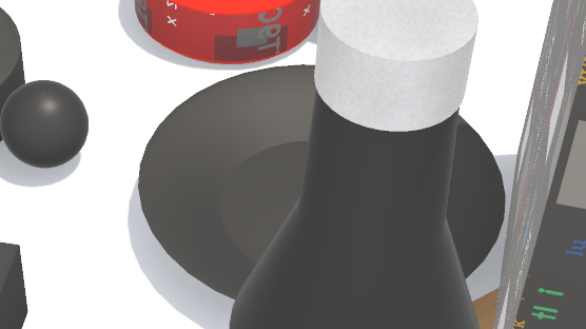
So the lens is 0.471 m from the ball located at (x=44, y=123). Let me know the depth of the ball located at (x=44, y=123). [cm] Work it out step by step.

Distance = 47.1 cm (from the question)
There's nothing to calculate: the depth is 47.1 cm.
